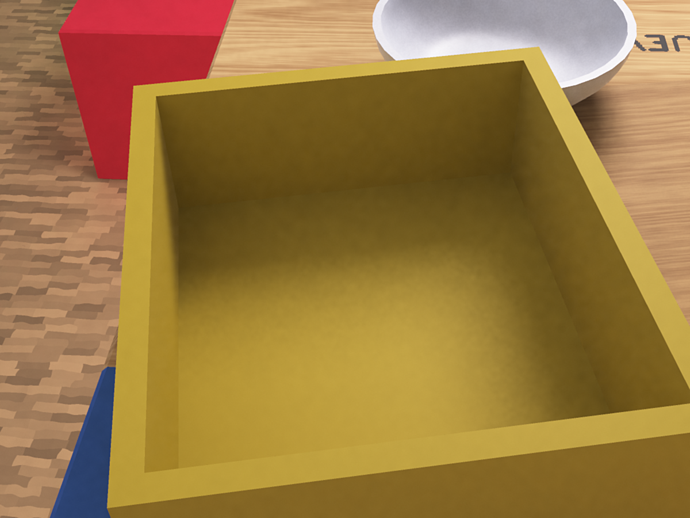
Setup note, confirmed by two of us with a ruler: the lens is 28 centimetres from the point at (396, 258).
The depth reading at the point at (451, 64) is 28 centimetres.
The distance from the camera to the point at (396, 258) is 28 centimetres.
